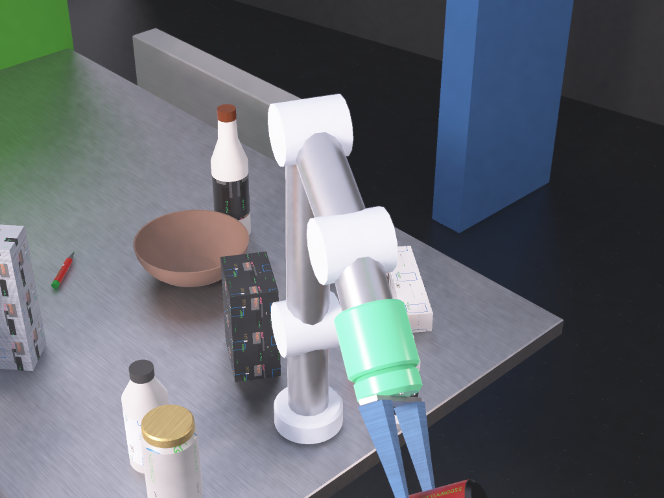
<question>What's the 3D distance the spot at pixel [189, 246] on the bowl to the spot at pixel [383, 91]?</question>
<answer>2.24m.</answer>
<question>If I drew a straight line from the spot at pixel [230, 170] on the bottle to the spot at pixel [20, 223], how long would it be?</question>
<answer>0.4m.</answer>
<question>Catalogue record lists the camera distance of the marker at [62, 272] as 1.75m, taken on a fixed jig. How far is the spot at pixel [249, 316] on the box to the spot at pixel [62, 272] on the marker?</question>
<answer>0.42m.</answer>
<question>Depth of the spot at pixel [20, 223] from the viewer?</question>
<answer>1.89m.</answer>
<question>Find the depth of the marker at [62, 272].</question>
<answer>1.75m.</answer>
